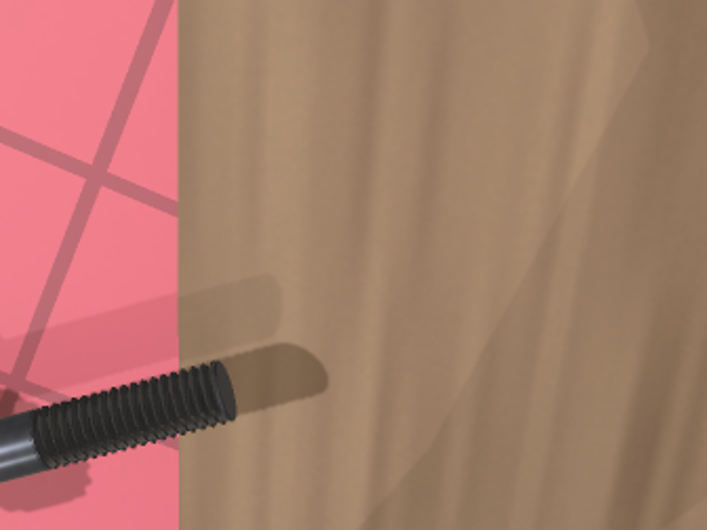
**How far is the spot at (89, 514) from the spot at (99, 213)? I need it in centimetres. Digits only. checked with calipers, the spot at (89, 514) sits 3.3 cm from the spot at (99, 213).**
3.3

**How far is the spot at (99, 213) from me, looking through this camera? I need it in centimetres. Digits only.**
9.9

